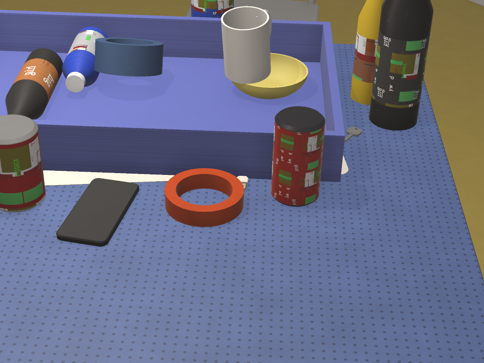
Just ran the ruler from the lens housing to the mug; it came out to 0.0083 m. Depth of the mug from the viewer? I think there's been a mix-up: it looks like 1.35 m, not 0.0083 m.
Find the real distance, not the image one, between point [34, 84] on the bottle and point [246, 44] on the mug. 0.329 m
